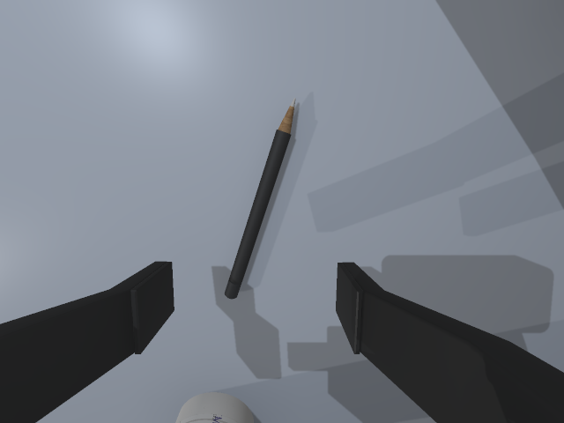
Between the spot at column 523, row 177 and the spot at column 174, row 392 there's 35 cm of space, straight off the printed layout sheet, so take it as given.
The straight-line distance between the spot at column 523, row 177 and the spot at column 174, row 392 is 35 cm.
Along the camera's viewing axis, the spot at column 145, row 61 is 18 cm out.
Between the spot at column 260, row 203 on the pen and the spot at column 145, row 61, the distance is 12 cm.
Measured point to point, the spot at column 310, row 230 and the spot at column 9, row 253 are 25 cm apart.
